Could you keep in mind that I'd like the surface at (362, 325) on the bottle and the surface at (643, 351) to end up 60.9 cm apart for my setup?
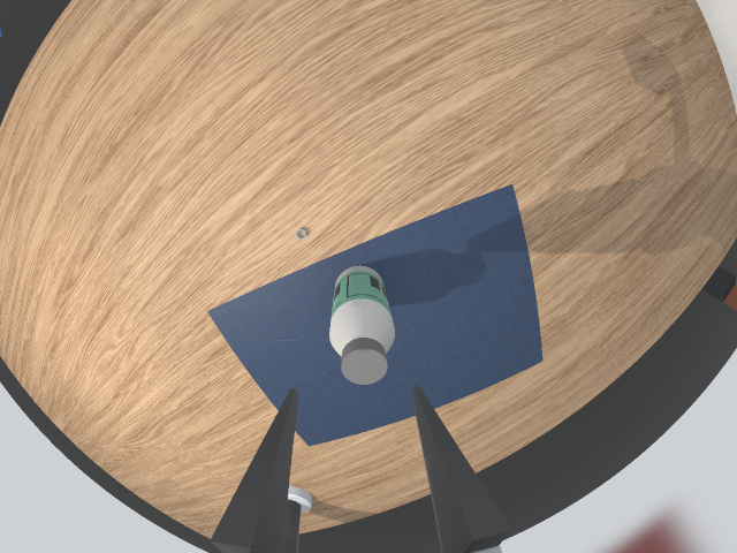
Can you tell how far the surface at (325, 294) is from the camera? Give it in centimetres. 31.2 cm
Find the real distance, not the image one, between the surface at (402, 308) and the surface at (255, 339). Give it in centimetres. 17 cm
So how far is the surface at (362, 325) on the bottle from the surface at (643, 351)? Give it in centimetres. 54.8 cm
